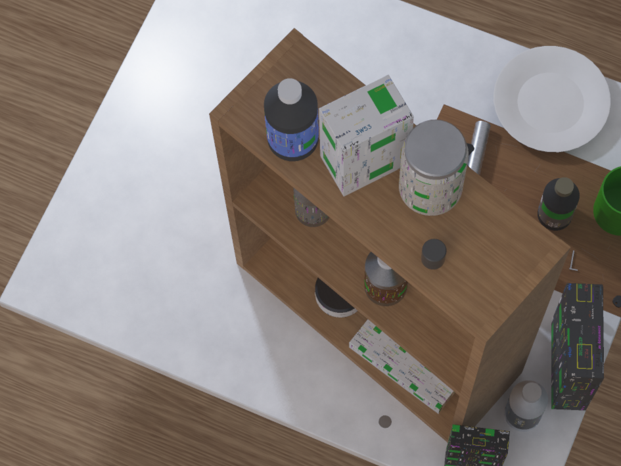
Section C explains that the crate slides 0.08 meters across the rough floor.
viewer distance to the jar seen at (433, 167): 2.04 meters
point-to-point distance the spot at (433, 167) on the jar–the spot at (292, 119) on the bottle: 0.19 meters
